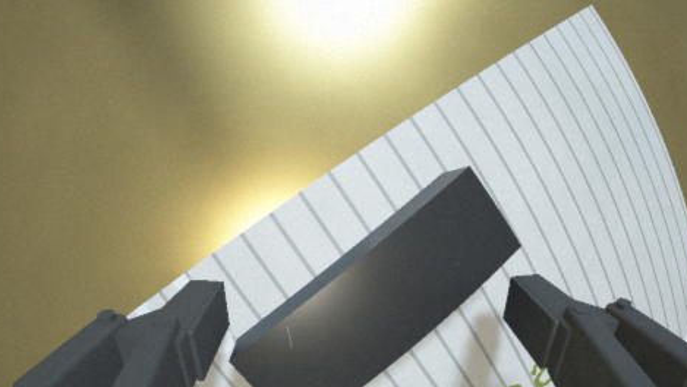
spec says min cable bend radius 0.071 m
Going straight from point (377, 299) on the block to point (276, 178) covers 0.046 m.
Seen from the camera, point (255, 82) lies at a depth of 0.109 m.
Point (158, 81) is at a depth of 0.104 m.
